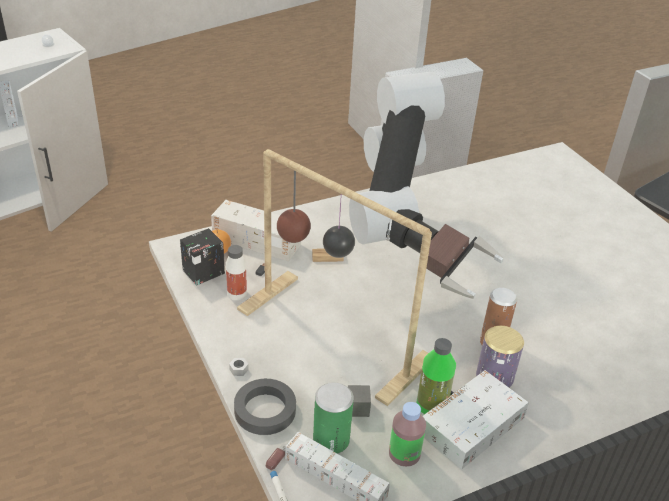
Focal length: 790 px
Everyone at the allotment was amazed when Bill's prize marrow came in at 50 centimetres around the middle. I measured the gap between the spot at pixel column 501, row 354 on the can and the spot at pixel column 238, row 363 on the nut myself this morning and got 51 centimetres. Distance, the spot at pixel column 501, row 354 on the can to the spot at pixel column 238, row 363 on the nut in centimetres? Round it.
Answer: 51 centimetres
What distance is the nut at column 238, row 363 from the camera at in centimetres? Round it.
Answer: 157 centimetres
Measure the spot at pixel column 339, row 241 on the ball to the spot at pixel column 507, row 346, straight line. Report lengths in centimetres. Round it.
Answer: 38 centimetres
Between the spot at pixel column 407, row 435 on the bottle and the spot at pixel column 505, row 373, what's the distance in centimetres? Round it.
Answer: 28 centimetres
